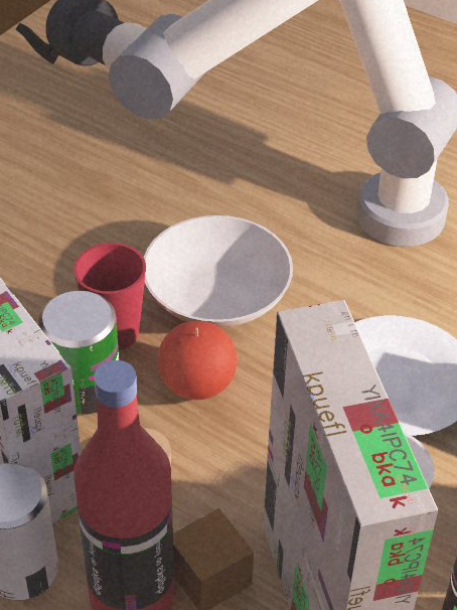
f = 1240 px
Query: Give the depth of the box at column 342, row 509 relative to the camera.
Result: The depth is 33.3 in.
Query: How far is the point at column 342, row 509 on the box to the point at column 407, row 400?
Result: Close to 16.6 in.
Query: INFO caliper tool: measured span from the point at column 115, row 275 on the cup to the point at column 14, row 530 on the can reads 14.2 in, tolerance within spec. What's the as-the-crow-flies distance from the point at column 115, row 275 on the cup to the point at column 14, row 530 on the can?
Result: The stated value is 14.2 in.
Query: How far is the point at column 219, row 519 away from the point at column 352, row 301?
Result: It comes to 14 in.
